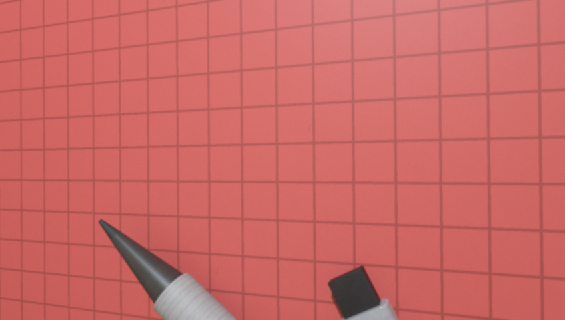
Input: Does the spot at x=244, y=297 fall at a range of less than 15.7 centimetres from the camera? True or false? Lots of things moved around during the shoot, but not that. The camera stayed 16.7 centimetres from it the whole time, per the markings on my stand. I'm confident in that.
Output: False
